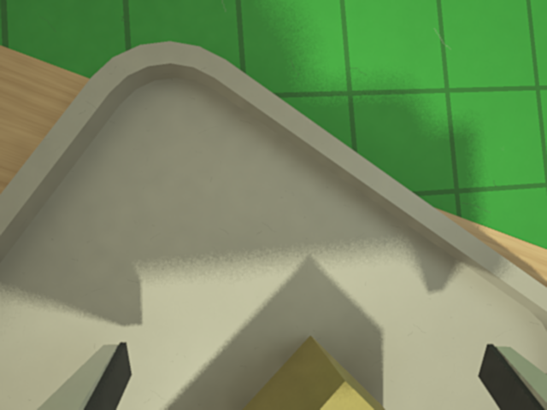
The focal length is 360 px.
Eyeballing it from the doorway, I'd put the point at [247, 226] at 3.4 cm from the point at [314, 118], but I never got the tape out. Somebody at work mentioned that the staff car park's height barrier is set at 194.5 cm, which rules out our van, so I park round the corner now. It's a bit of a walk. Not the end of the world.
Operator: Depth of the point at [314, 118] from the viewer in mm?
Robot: 126 millimetres
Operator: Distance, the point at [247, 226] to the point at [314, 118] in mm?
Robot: 44 millimetres
